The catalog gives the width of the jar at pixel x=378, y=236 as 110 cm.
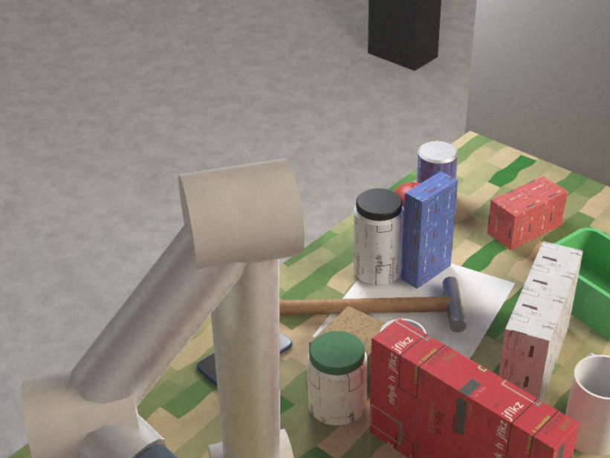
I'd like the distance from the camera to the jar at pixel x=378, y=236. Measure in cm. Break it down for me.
110 cm can't be right, so I'll go by the picture.
Real span ≈ 8.0 cm
Edges: (354, 236), (402, 236)
Span in pixels = 402 − 354 = 48 px
Focal length ≈ 980 px
Distance = focal length × real span / span in pixels = 980 × 8.0 / 48 = 163.3 cm
